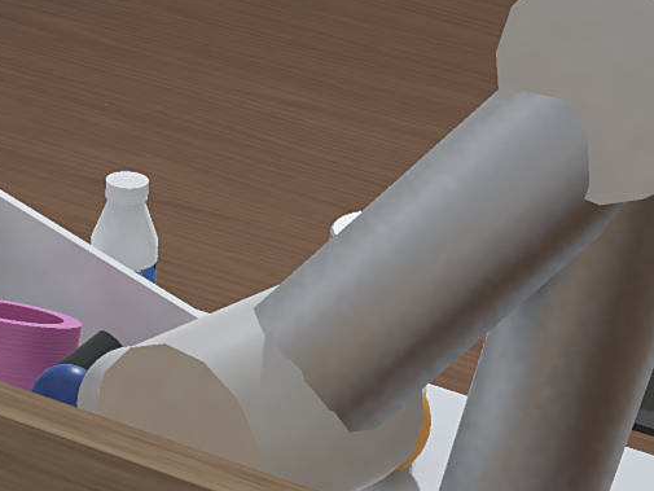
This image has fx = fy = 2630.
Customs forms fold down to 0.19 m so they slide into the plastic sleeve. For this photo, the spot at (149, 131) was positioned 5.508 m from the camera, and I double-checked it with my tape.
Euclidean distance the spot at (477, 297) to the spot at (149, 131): 4.076 m
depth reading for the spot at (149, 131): 5.508 m
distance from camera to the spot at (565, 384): 1.531 m
